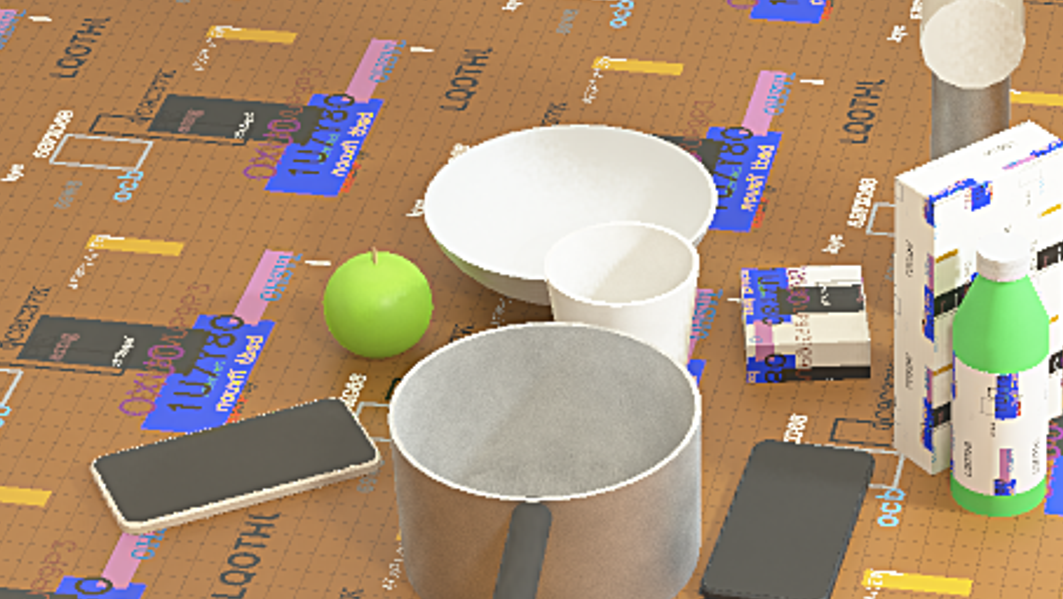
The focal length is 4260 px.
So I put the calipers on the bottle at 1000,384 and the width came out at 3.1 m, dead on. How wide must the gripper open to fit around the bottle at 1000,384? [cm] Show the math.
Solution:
3.1 m can't be right, so I'll go by the picture.
Depth ≈ 235.0 cm
Edge pixels: (954, 373), (1048, 375)
Size in the image = √((1048 - 954)² + (375 - 373)²) = 94 px
True size = depth · size in the image / focal length = 235.0 · 94 / 4260 = 5.2 cm
